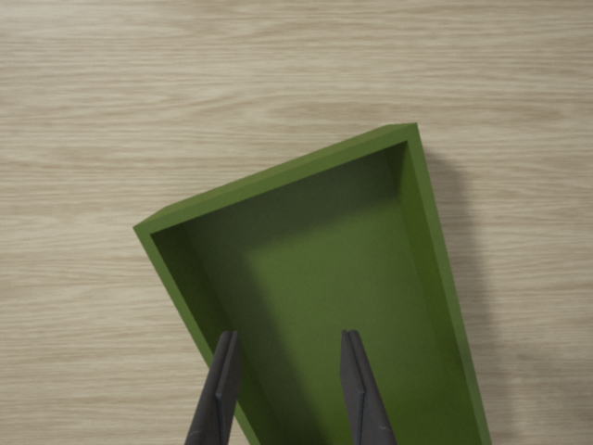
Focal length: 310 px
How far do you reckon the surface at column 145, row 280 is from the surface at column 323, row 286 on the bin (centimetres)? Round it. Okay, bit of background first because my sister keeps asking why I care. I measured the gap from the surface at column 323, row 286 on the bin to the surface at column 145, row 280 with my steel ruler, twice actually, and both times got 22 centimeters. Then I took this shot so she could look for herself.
22
